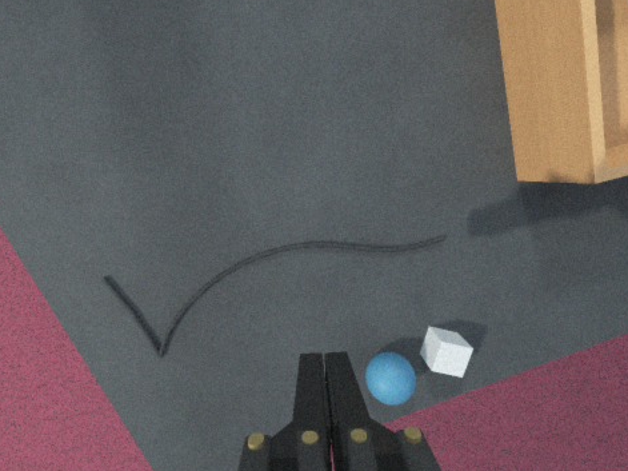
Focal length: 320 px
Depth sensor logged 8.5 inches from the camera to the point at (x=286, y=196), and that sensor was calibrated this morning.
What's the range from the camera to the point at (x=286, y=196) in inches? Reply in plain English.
The stated value is 8.5 inches.
